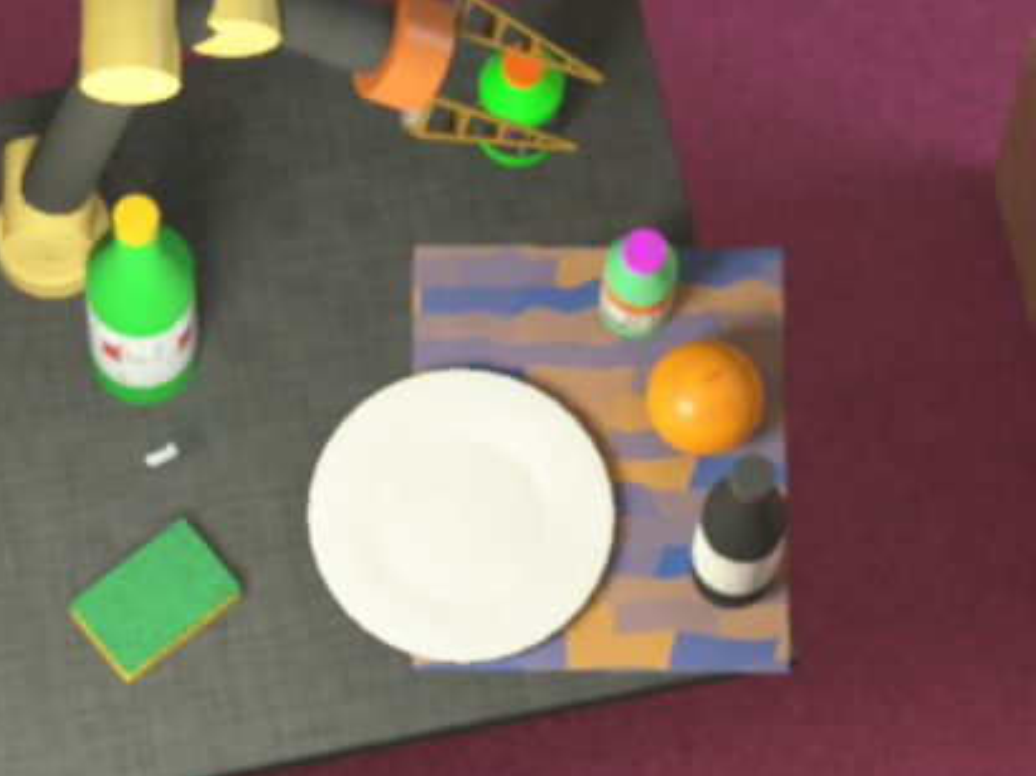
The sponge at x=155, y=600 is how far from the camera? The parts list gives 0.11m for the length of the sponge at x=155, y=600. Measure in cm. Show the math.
Real size = 11.0 cm (given)
Opposite edges: (97, 644), (213, 555)
Size in the image = √((213 - 97)² + (644 - 555)²) = 146 px
Focal length ≈ 6770 px
Distance from the camera = focal length · real size / size in the image = 6770 · 11.0 / 146 = 510.1 cm
